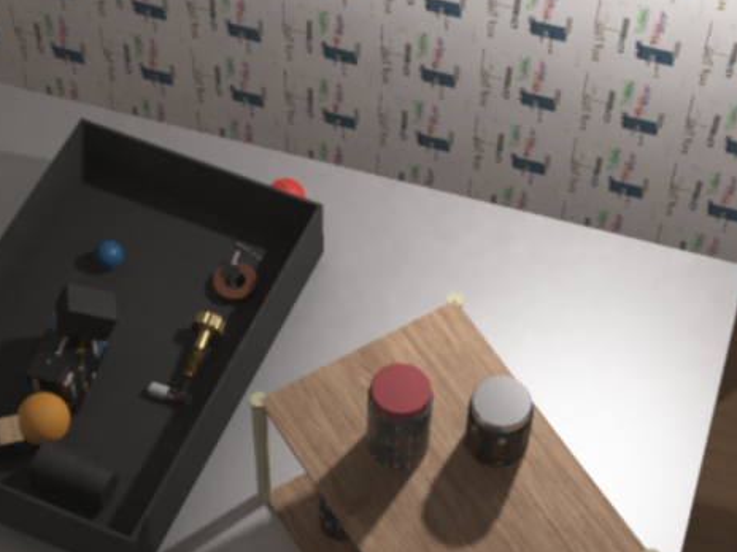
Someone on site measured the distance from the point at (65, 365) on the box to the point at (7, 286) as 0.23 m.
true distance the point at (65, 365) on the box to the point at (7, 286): 0.23 m
